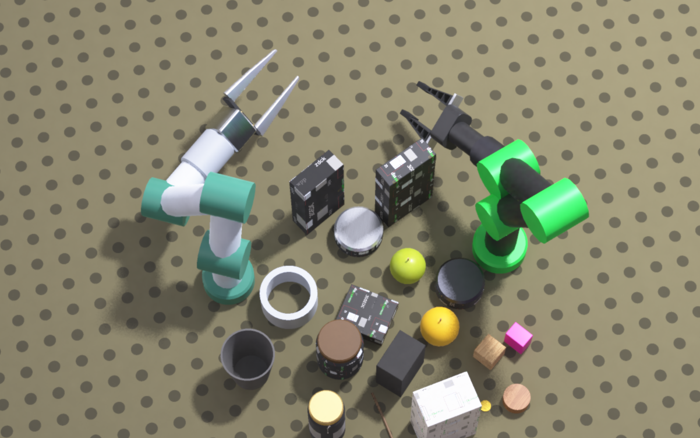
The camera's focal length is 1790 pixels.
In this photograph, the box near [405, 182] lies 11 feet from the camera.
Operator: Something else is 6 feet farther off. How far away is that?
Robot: 17 feet.
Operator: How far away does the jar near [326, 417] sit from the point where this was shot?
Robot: About 10.5 feet.
